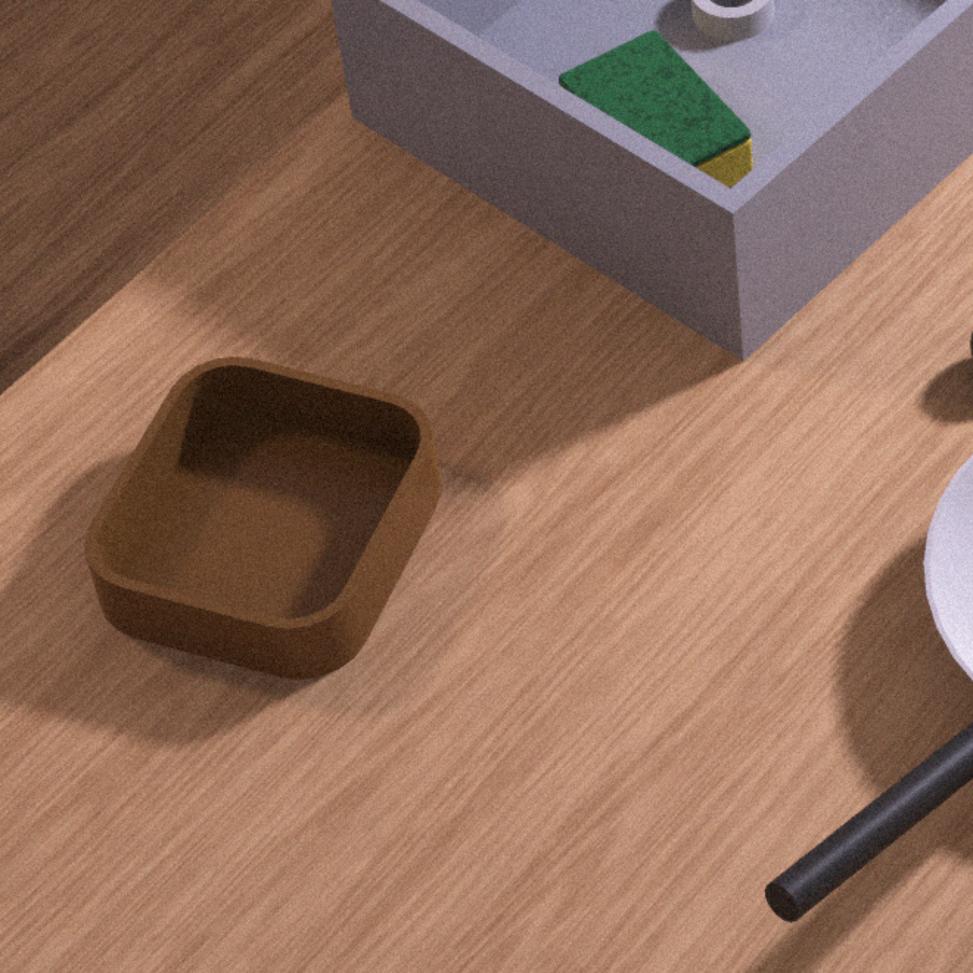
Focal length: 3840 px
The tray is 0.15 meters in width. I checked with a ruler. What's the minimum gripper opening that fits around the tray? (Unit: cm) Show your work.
True span = 15.0 cm (as stated)
No estimate is needed, so the answer is 15.0 cm.
